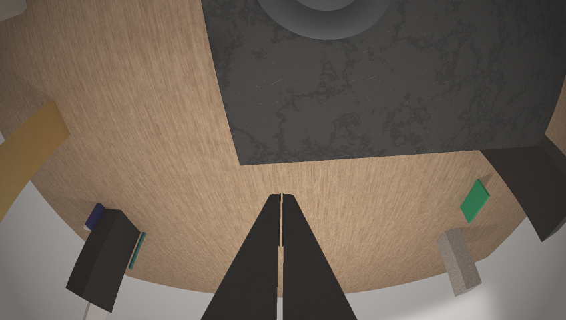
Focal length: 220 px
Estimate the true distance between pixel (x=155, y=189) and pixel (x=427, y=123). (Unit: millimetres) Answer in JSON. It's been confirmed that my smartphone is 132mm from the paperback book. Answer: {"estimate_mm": 2038}
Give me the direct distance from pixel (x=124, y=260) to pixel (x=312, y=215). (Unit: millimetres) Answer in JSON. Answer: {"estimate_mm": 2228}
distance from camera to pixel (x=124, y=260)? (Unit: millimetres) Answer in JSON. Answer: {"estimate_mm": 1916}
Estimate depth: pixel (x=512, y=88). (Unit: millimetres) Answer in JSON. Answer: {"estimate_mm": 317}
